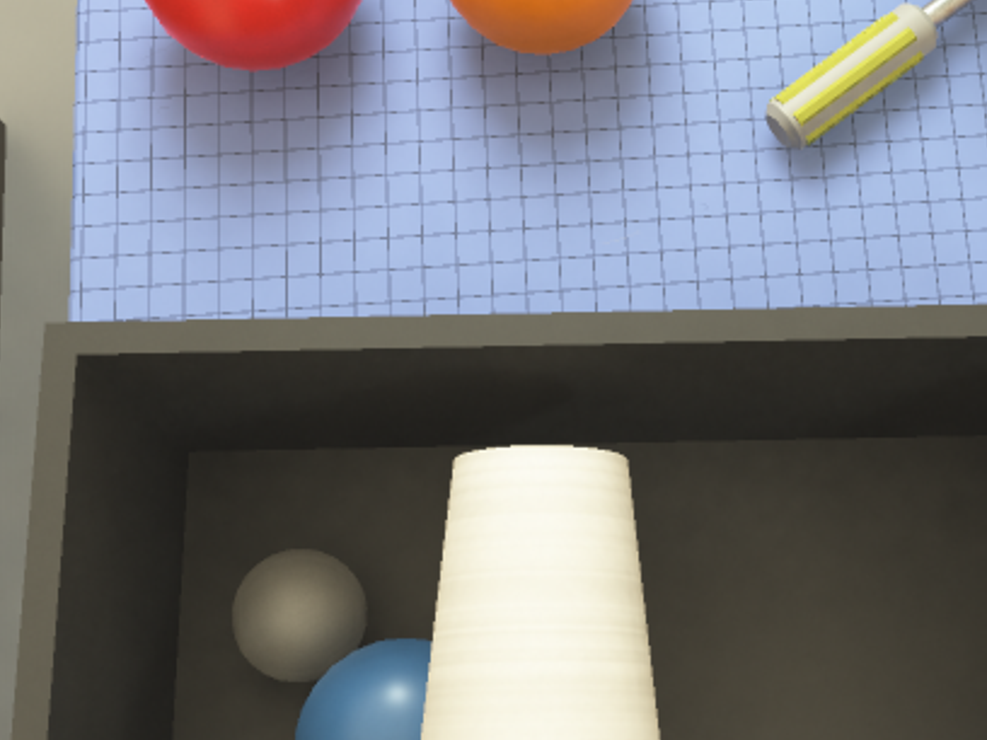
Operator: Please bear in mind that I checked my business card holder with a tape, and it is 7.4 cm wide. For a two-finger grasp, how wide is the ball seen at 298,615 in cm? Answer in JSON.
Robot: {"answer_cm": 4.2}
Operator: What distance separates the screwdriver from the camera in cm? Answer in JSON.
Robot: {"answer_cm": 64.9}
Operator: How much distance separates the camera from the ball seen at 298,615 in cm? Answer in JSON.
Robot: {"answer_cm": 57.2}
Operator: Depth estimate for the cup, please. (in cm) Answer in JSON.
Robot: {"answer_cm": 49.6}
